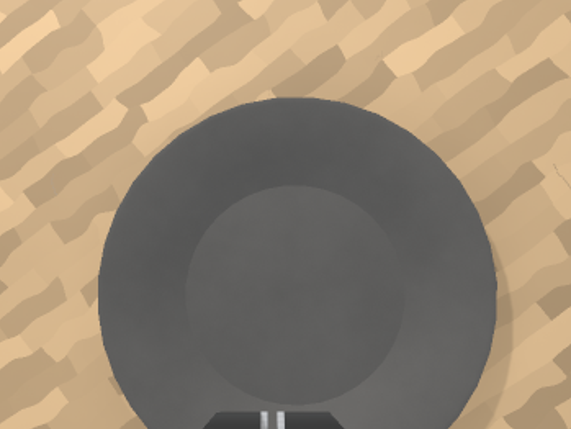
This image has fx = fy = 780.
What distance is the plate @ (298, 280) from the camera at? Around 437 mm.
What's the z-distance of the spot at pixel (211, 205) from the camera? About 441 mm from the camera.
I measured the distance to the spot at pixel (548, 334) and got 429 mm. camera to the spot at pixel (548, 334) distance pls You said it's 429 mm.
